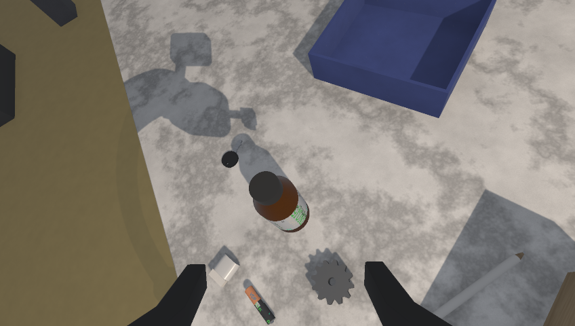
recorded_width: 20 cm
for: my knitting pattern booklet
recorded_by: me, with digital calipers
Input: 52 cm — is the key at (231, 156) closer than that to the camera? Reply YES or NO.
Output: YES.
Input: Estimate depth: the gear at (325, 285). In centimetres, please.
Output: 30 cm, roughly.
